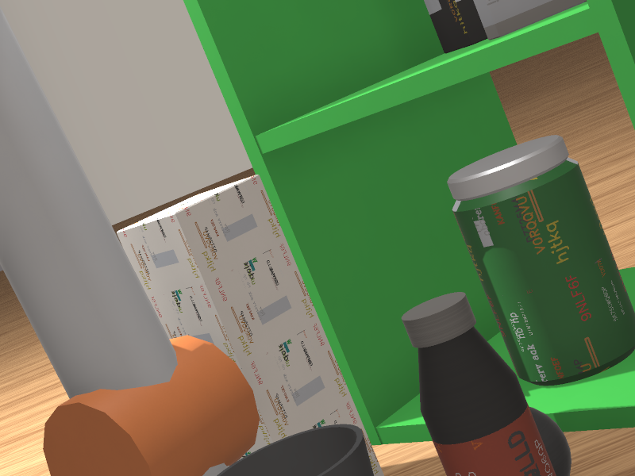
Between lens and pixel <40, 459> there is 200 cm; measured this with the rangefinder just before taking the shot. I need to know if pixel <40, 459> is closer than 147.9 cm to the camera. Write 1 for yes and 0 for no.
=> 0
